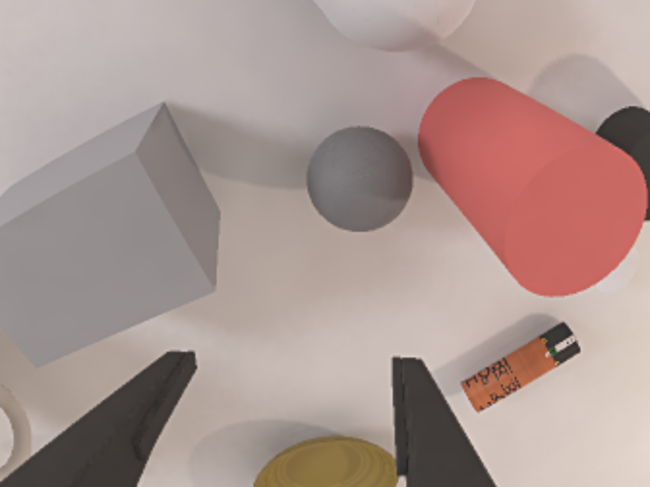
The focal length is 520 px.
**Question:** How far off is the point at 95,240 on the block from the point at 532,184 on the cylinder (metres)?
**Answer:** 0.127

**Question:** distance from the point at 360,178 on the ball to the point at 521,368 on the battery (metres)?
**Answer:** 0.161

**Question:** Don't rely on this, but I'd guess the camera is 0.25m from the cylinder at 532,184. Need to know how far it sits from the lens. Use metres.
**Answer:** 0.131

